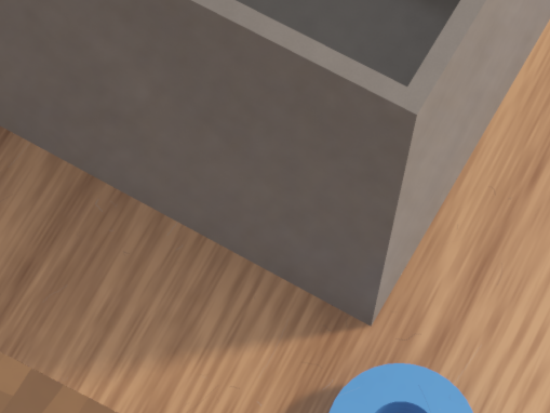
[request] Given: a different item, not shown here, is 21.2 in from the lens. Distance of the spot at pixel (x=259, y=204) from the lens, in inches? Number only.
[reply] 29.1
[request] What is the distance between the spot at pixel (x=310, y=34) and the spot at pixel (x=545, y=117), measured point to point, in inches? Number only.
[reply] 4.9
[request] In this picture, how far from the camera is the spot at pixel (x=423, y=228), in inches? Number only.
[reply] 31.2
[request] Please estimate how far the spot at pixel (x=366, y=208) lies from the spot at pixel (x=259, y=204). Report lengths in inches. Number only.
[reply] 2.8
